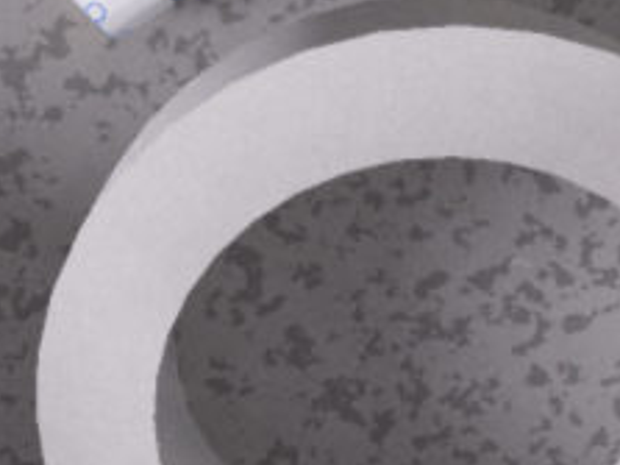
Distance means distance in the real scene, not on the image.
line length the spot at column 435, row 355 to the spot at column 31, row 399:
65 millimetres.
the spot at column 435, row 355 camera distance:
171 millimetres.
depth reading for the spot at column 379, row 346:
170 millimetres.
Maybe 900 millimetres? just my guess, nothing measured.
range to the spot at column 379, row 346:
170 millimetres.
